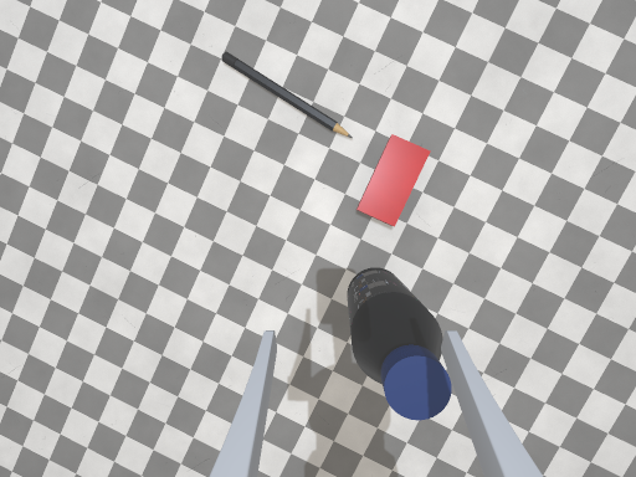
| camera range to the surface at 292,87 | 31.9 cm. |
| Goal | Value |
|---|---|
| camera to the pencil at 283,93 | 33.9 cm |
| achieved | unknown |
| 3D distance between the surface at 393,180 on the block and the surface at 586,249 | 19.4 cm. |
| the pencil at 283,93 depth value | 31.1 cm. |
